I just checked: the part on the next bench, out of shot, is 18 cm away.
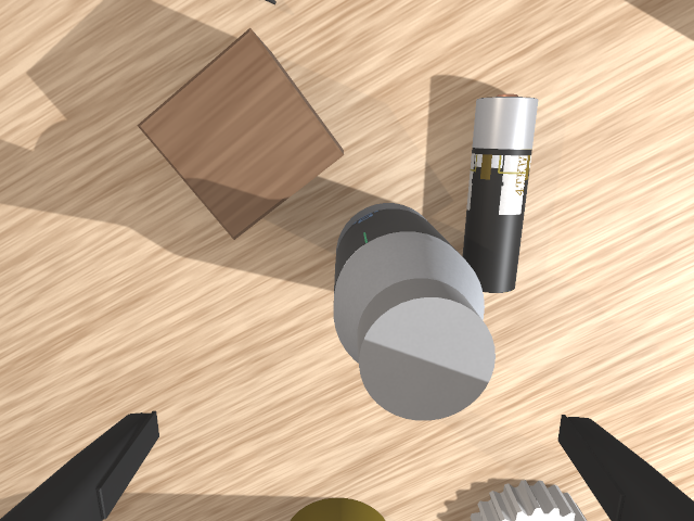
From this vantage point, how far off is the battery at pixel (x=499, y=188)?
16.1 cm
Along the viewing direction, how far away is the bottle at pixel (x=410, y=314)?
9.7 cm
